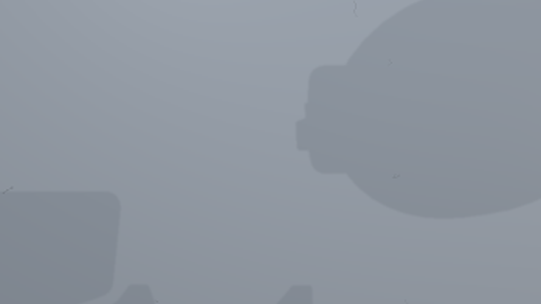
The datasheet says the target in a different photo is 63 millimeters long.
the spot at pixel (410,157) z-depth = 177 millimeters
